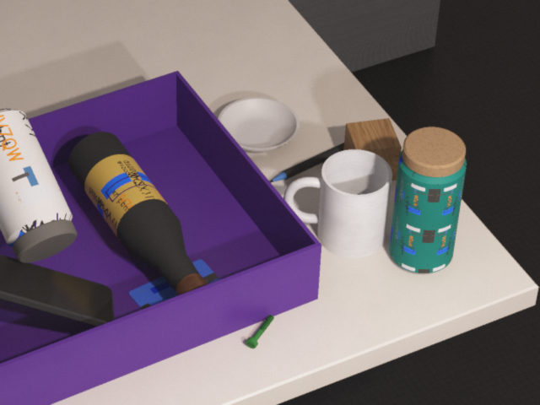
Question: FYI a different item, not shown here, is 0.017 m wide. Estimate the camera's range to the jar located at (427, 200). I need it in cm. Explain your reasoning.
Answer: Actual span ≈ 6.4 cm
Opposite edges: (395, 195), (460, 205)
Apparent span = √((460 - 395)² + (205 - 195)²) = 66 px
Focal length ≈ 1660 px
Depth = focal length · actual span / apparent span = 1660 · 6.4 / 66 = 161.0 cm
